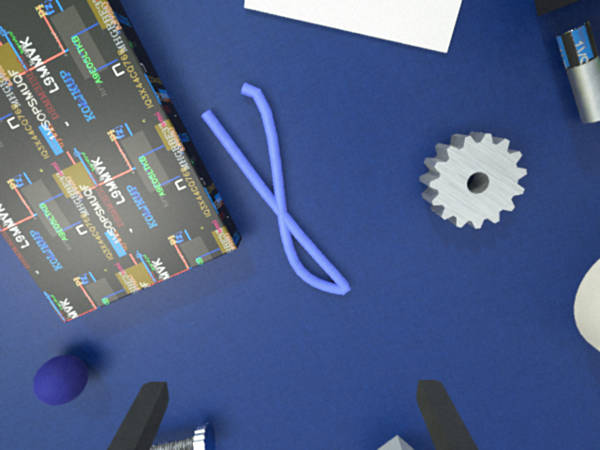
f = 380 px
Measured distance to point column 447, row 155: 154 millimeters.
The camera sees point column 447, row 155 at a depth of 154 millimeters.
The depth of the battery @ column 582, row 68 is 148 millimeters.
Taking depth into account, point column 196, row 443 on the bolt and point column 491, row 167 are 194 millimeters apart.
